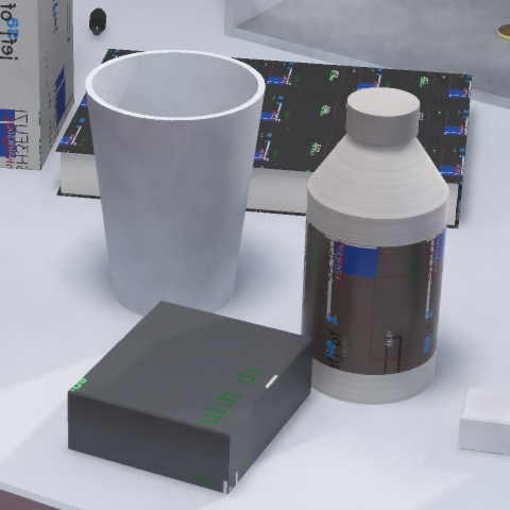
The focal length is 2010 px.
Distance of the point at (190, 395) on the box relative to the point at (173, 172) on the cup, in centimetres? 11.6
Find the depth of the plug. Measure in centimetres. 124.4
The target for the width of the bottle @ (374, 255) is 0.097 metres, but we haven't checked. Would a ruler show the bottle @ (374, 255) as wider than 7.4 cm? no
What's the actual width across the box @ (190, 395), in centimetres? 8.6
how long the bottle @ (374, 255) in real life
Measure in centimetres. 13.7
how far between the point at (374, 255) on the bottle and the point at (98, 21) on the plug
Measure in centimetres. 45.4
